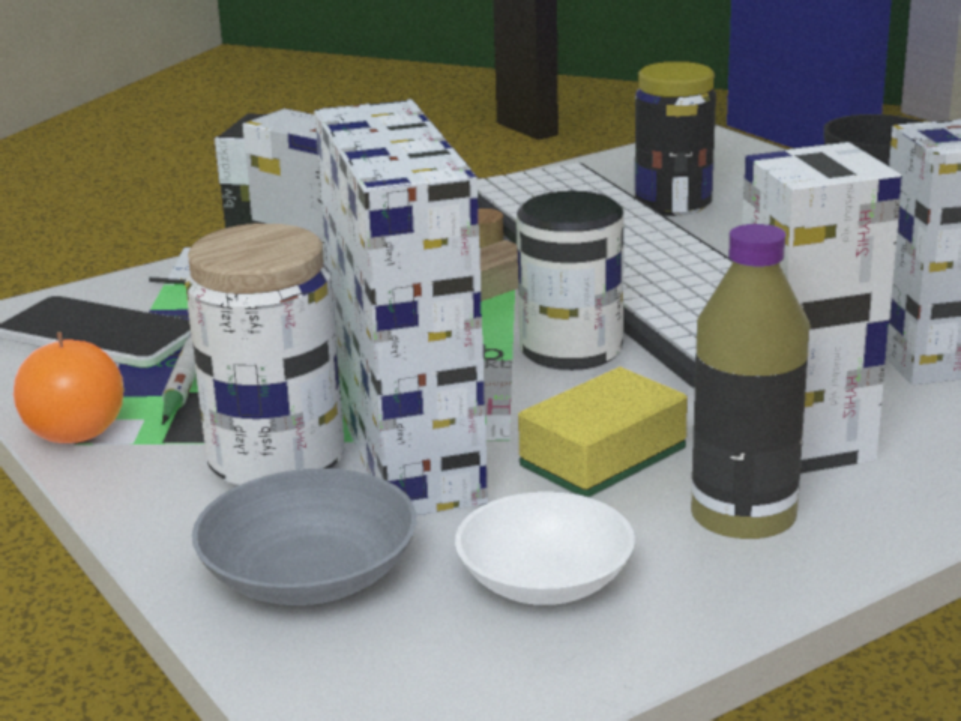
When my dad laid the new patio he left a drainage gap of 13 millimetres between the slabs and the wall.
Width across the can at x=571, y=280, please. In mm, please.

72 mm.

